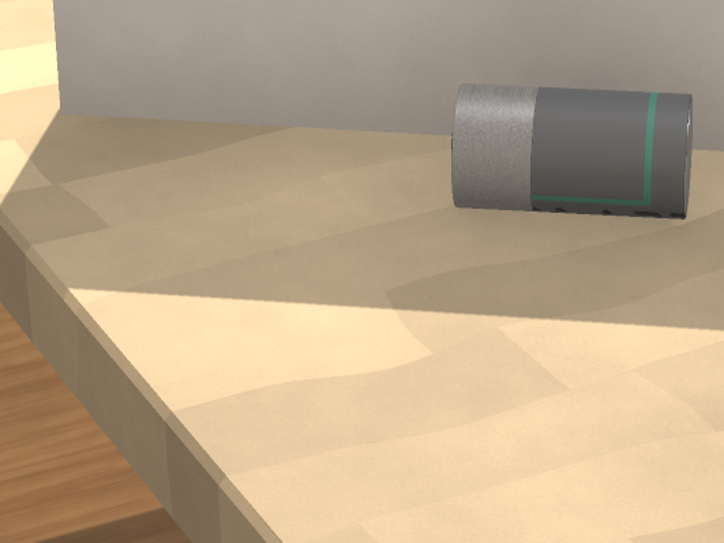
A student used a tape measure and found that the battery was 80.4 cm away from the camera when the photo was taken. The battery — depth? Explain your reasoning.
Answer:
Distance ≈ 80.4 cm (given)
Answer: 80.4 cm
